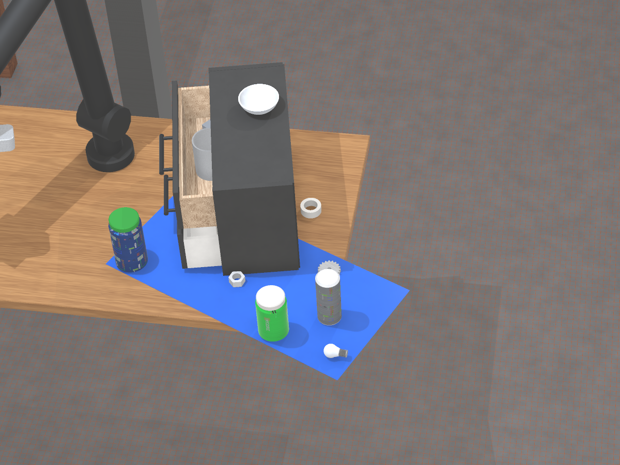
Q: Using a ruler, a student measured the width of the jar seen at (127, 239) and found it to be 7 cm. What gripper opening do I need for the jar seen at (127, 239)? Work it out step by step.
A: Actual span ≈ 7.0 cm (as stated)
Answer: 7.0 cm
